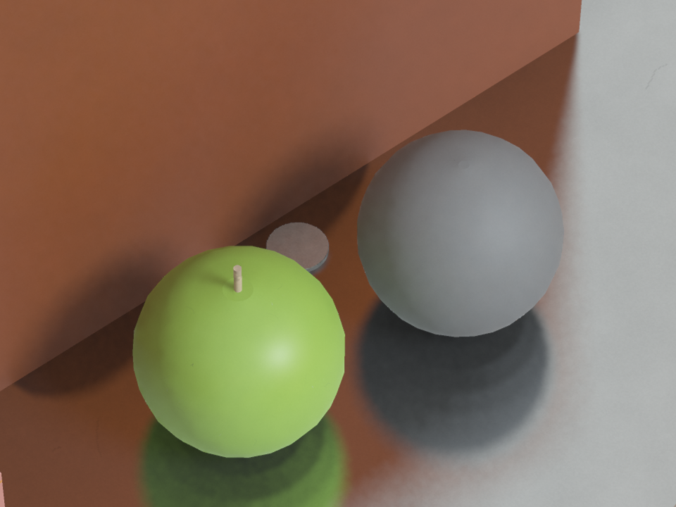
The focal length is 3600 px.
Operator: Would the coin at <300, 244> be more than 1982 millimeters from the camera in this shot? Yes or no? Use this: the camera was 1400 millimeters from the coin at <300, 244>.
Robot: No
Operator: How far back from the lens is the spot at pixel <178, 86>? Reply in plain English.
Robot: The z-distance from the camera to the spot at pixel <178, 86> is 1309 millimeters.
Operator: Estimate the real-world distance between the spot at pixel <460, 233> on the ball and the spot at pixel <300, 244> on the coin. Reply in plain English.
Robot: Taking depth into account, the spot at pixel <460, 233> on the ball and the spot at pixel <300, 244> on the coin are 102 millimeters apart.
